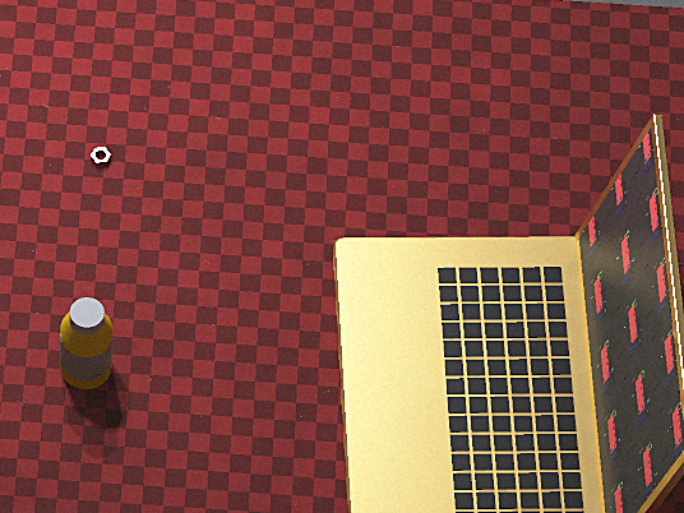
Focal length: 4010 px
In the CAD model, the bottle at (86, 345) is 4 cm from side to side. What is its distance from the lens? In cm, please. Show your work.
Physical size ≈ 4.0 cm, as given
Endpoints: (60, 343), (111, 343)
Apparent size = 111 − 60 = 51 px
Distance from the camera = focal length × physical size / apparent size = 4010 × 4.0 / 51 = 314.5 cm
